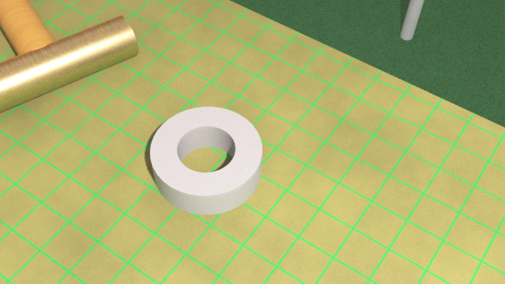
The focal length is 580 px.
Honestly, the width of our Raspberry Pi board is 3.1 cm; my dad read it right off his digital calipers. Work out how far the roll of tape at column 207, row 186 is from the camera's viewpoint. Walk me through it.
Real size: about 5.9 cm
Edge pixels: (151, 160), (261, 160)
Size in pixels = 261 - 151 = 110 px
Distance = focal length * real size / size in pixels = 580 * 5.9 / 110 = 31.1 cm
